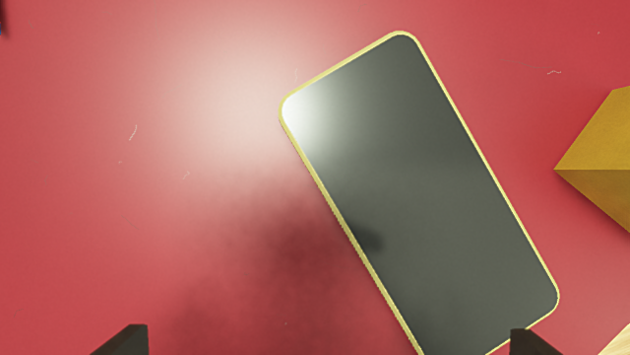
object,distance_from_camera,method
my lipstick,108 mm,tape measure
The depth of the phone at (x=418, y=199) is 175 mm.
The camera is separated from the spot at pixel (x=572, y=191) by 189 mm.
